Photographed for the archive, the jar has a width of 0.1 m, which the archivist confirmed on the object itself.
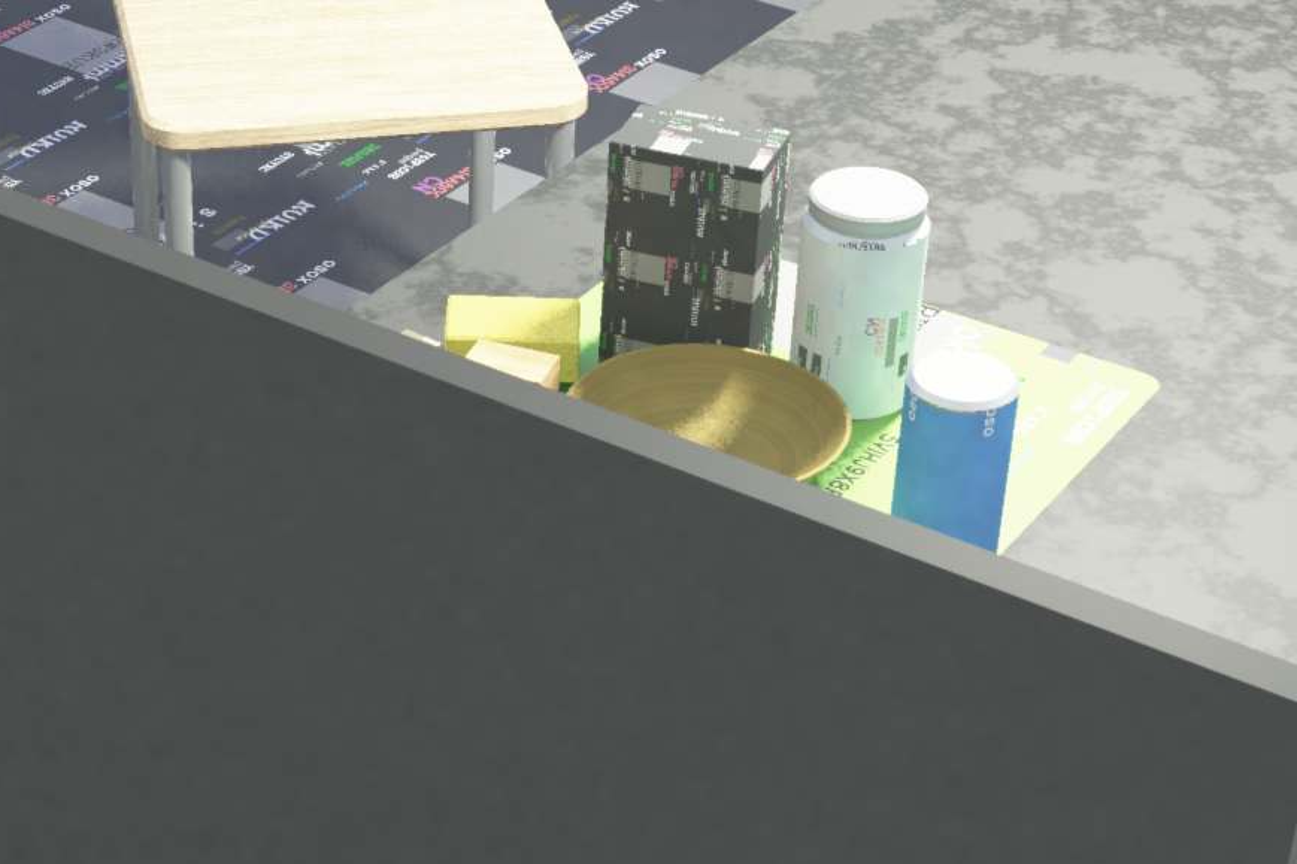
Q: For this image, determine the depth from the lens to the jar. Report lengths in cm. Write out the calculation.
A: True size ≈ 10.0 cm (as stated)
Edges: (796, 288), (919, 300)
Size in pixels = √((919 - 796)² + (300 - 288)²) = 124 px
Focal length ≈ 3110 px
Depth = focal length · true size / size in pixels = 3110 · 10.0 / 124 = 250.8 cm
